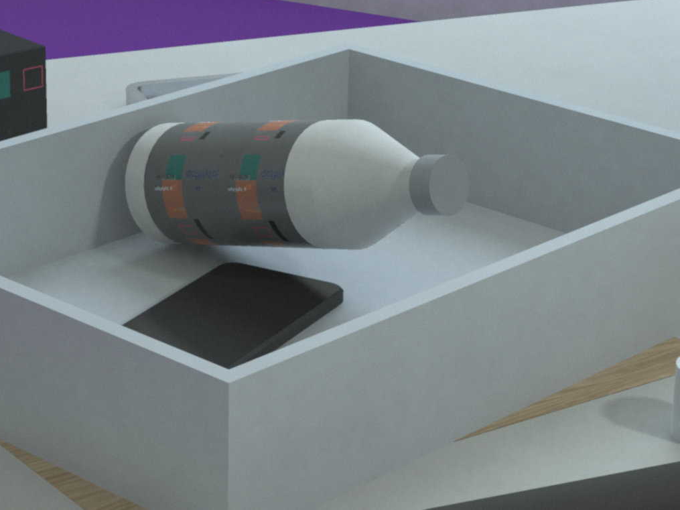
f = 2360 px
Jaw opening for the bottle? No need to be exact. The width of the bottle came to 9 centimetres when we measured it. 9 centimetres
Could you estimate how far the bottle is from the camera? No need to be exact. about 165 centimetres
